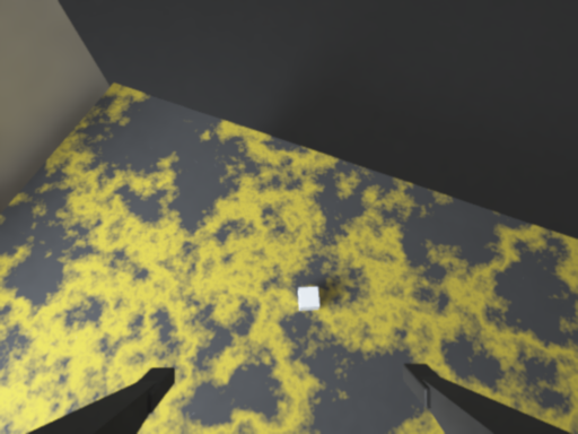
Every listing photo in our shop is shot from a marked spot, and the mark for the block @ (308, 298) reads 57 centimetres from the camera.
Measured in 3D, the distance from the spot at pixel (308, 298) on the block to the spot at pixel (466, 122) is 180.8 centimetres.
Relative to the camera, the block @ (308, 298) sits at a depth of 57 centimetres.
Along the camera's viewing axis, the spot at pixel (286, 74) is 208.4 centimetres out.
